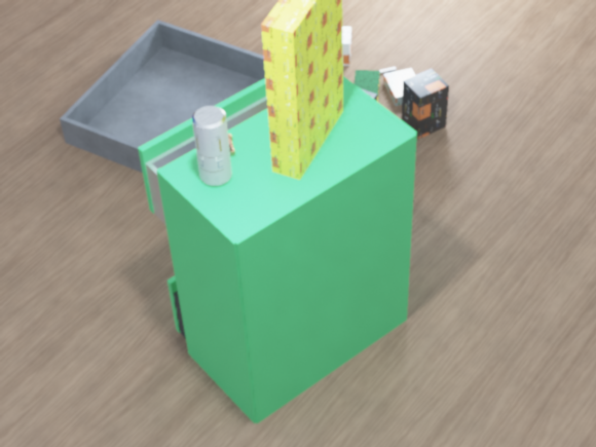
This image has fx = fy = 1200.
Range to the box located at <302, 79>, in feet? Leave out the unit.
6
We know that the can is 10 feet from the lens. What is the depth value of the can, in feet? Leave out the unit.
10
